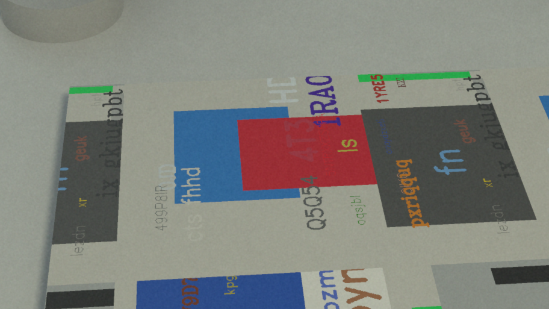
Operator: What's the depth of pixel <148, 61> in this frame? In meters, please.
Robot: 0.499 m
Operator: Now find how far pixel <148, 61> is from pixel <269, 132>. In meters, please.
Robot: 0.093 m
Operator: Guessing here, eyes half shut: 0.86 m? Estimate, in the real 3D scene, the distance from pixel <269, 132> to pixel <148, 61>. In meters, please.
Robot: 0.093 m
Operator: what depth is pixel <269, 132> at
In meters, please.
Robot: 0.434 m
